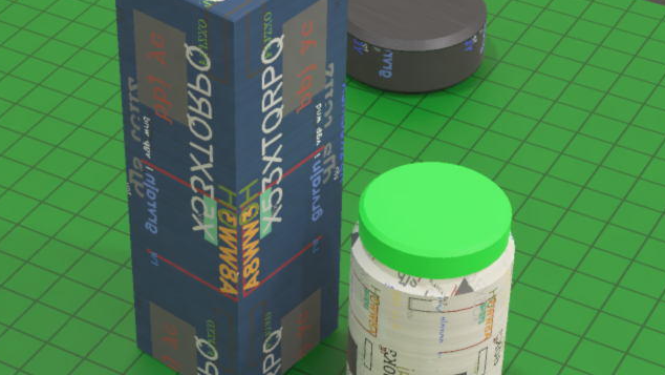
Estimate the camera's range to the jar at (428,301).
Approximately 28.2 inches.
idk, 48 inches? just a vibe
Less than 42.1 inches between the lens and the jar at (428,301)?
yep
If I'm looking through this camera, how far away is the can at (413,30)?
Around 38.1 inches.
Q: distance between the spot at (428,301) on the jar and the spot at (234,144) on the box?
Close to 4 inches.
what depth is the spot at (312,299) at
About 31.4 inches from the camera.
